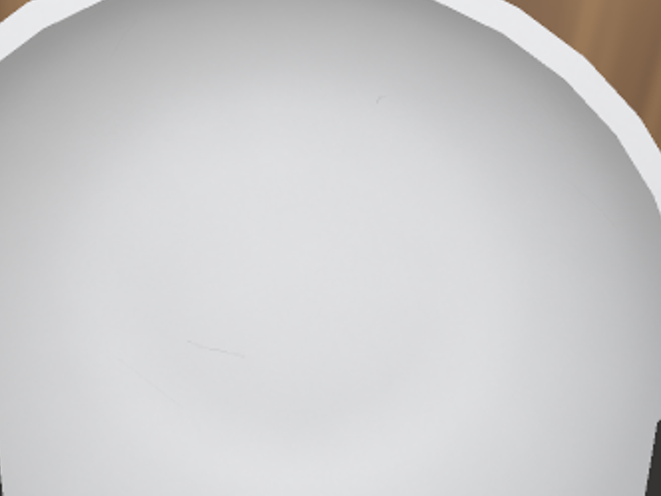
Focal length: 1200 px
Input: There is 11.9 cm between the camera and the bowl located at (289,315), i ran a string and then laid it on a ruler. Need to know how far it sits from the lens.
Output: 11.9 cm
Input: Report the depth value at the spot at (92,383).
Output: 12.1 cm
